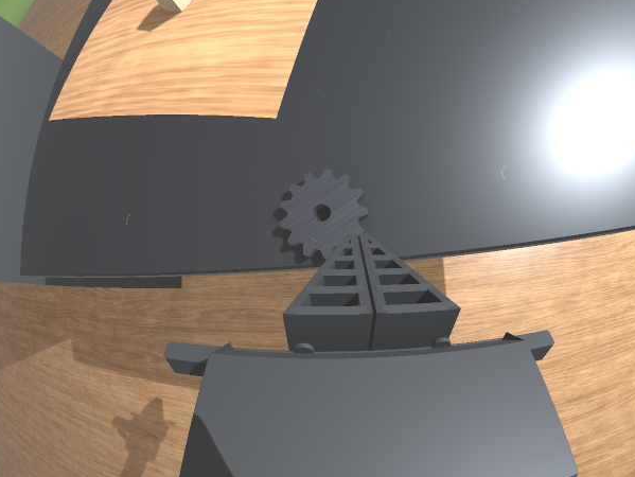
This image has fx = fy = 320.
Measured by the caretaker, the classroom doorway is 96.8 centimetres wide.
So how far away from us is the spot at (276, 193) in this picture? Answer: 21.7 centimetres
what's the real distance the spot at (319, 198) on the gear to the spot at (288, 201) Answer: 2.1 centimetres
